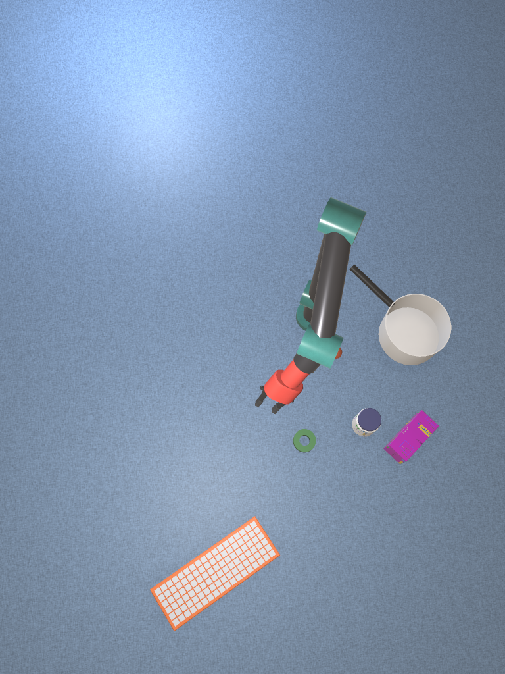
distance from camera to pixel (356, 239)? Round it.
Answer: It's about 7 ft away.
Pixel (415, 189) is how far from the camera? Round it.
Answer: Approximately 7 ft.
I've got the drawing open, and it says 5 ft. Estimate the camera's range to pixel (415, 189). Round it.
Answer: It's 5 ft away.
